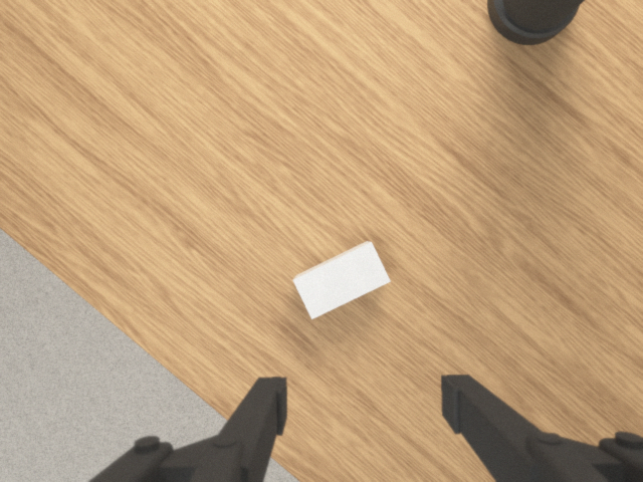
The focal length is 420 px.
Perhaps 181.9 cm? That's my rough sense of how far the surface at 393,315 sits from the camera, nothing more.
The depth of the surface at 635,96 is 45.3 cm.
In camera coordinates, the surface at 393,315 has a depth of 46 cm.
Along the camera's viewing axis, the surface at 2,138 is 46.1 cm out.
